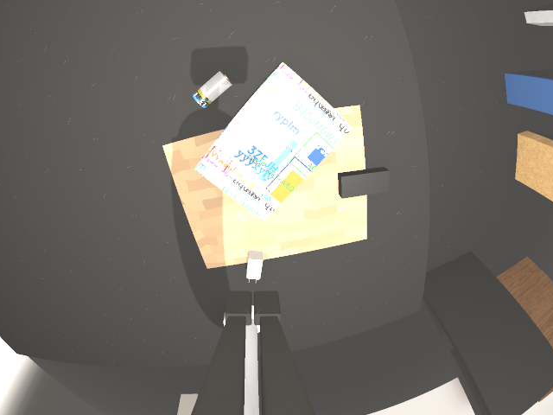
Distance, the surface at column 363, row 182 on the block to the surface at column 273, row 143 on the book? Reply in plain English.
Going straight from the surface at column 363, row 182 on the block to the surface at column 273, row 143 on the book covers 15.2 cm.
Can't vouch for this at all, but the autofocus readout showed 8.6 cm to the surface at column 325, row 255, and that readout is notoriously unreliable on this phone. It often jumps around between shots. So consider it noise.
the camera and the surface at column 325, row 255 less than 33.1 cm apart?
no
